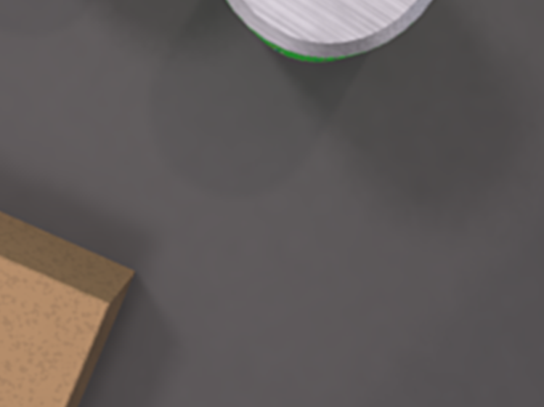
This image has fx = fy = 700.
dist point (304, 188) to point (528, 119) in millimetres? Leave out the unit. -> 108
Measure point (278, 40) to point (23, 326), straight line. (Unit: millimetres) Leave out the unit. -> 169
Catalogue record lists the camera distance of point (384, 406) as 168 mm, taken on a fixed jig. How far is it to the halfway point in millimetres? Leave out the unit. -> 84
